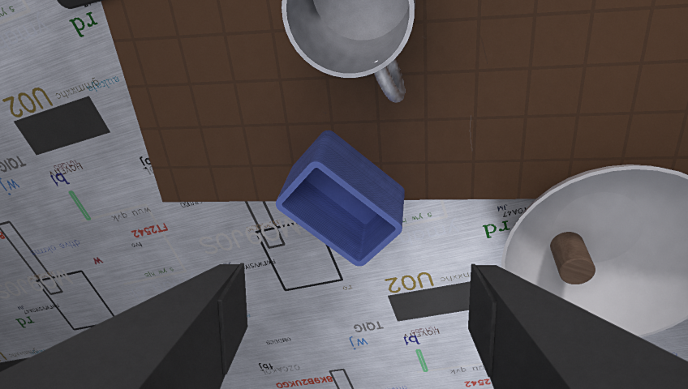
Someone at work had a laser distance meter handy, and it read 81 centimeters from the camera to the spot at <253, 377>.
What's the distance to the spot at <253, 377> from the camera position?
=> That's 81 centimeters.
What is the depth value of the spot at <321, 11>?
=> The camera is 50.9 centimeters from the spot at <321, 11>.
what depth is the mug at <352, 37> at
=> Depth: 51.8 centimeters.
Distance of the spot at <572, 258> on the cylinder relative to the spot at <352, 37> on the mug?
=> I get 32.5 centimeters.
